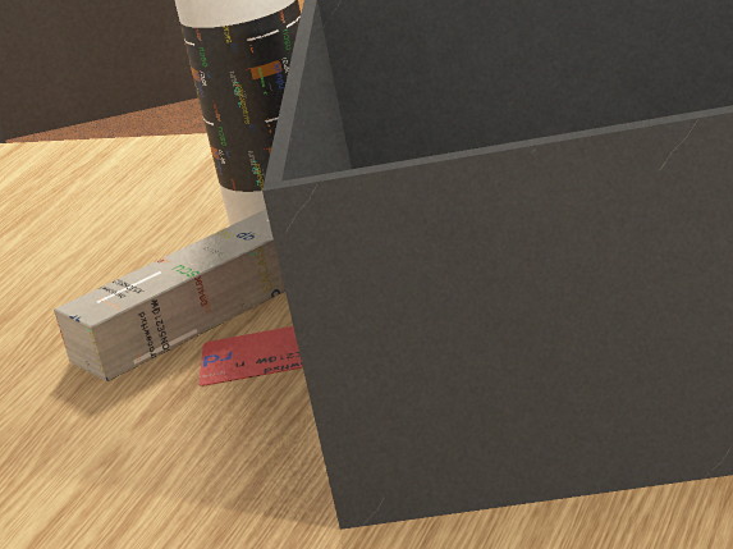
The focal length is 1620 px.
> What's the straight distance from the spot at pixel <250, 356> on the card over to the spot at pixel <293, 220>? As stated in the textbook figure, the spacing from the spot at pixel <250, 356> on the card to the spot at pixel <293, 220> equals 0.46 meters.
0.46 meters
